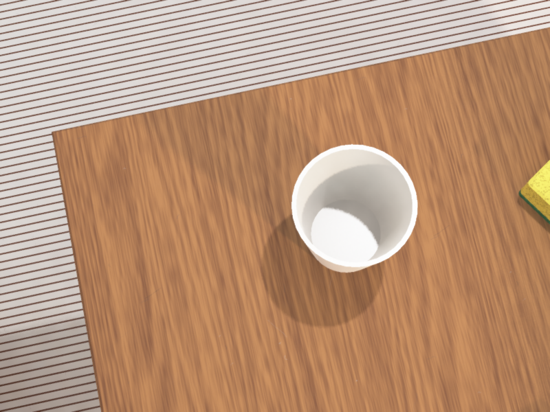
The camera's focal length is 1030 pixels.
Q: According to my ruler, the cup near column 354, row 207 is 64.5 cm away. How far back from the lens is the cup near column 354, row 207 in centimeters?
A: 64.5 cm, going by the figure you gave.
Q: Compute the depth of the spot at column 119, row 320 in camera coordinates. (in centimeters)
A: Depth: 63.4 cm.
